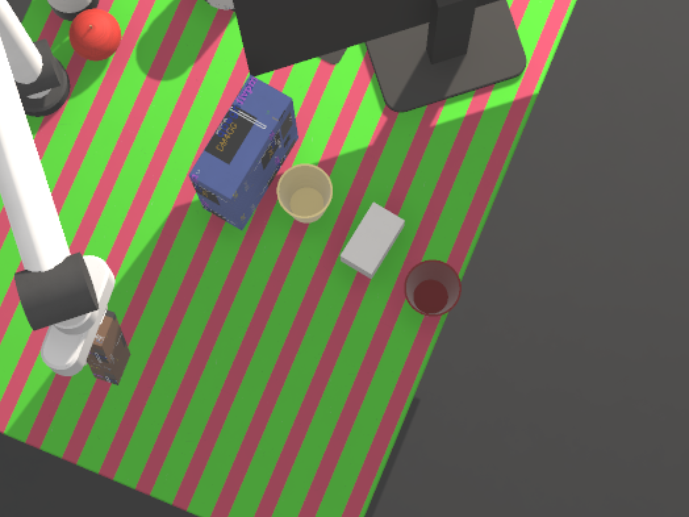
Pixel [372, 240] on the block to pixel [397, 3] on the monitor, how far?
1.2 feet.
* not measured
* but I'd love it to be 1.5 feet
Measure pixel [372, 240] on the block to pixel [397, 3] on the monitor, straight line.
1.2 feet.
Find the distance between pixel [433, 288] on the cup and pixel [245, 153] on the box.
1.2 feet.
